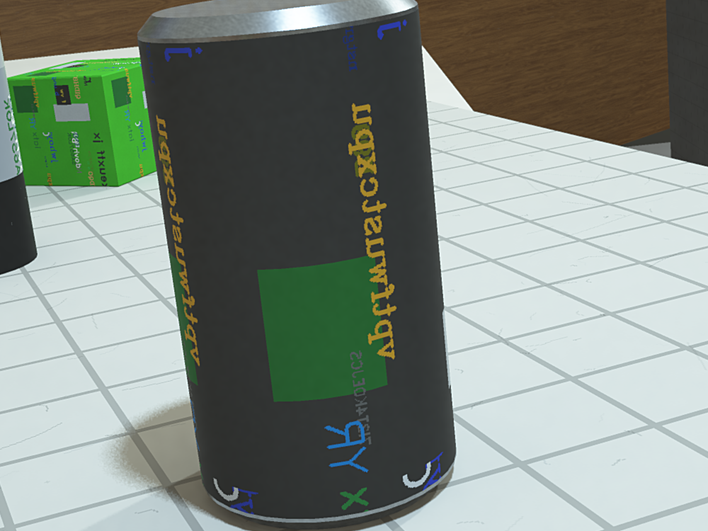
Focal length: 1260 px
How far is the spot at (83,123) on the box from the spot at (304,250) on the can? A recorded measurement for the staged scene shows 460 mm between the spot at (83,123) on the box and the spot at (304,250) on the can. 460 mm
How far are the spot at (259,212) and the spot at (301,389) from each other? approximately 42 mm
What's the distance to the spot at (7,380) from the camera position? approximately 423 mm
